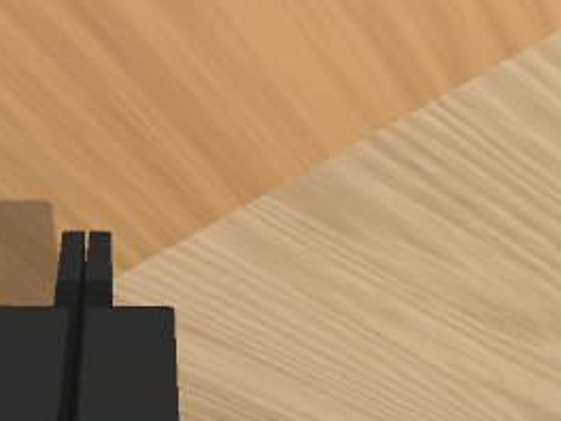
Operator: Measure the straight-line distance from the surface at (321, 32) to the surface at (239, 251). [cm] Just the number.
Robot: 7.6
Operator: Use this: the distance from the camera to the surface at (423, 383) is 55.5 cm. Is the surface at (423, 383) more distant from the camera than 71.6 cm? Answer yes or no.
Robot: No.
